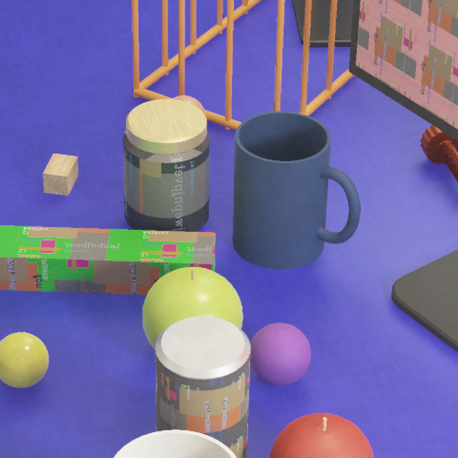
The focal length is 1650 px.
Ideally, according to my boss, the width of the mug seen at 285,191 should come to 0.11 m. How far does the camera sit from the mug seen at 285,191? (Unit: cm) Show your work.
Real size ≈ 10.4 cm
Edge pixels: (234, 190), (356, 190)
Size in the image = 356 - 234 = 122 px
Depth = focal length * real size / size in the image = 1650 * 10.4 / 122 = 140.7 cm
